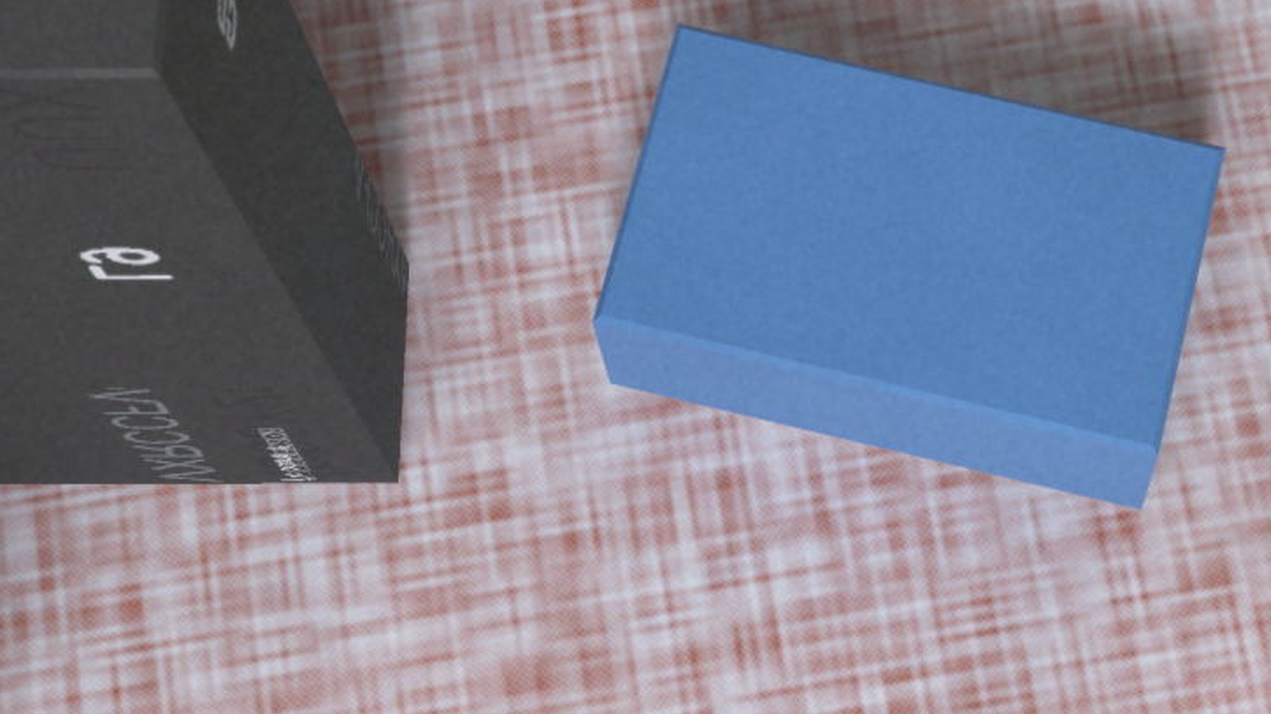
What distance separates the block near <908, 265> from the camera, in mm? Its depth is about 499mm.
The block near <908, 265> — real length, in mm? Estimated 86mm.
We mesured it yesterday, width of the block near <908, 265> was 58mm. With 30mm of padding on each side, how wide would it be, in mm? Going by the figure you gave, it's 118mm.
